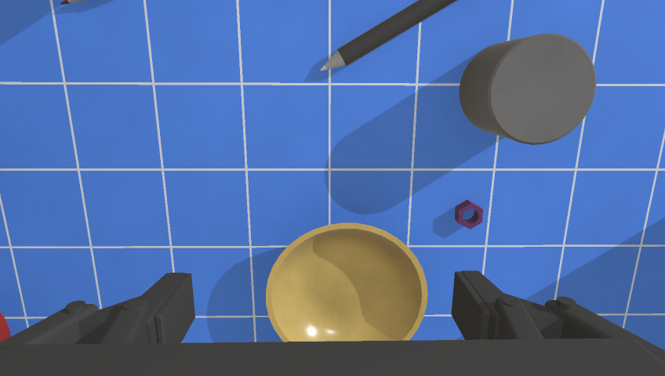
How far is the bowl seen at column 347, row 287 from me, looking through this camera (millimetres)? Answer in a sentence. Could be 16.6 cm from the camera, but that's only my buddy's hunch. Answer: The depth at the bowl seen at column 347, row 287 is 229 mm.
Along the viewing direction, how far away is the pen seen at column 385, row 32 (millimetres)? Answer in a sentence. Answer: The range from the camera to the pen seen at column 385, row 32 is 190 mm.
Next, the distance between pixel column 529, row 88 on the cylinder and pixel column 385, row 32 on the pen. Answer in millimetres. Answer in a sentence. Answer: Pixel column 529, row 88 on the cylinder and pixel column 385, row 32 on the pen are 68 mm apart.
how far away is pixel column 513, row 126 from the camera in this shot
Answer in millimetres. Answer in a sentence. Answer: Relative to the camera, pixel column 513, row 126 sits at a depth of 171 mm.
